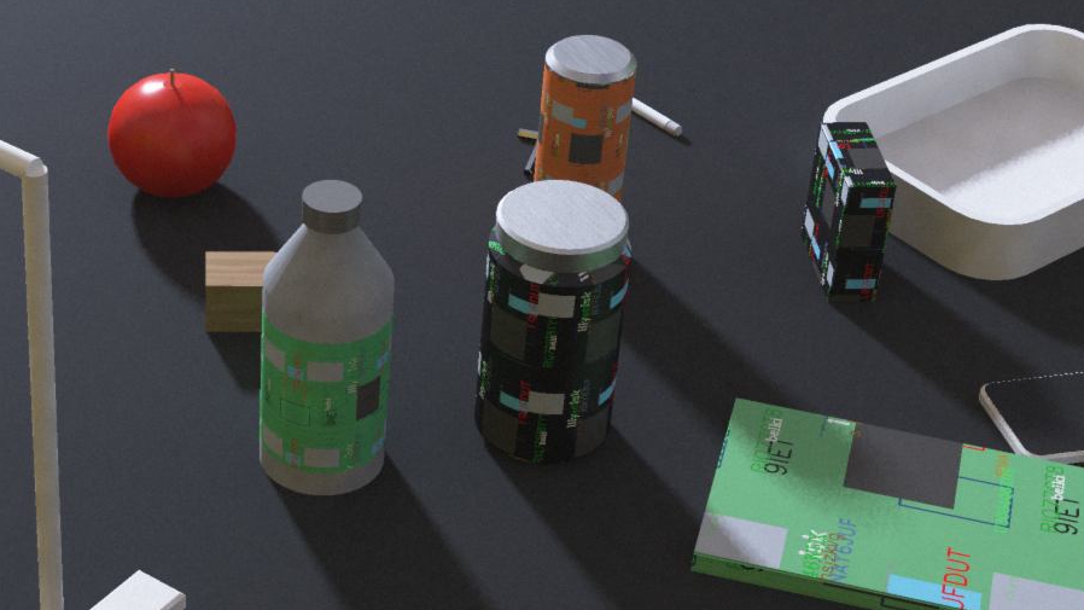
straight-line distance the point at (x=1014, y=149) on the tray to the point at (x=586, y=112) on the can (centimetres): 36
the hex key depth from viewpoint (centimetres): 161
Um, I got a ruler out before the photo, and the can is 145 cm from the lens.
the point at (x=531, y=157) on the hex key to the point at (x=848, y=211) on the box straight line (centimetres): 23
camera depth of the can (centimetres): 145
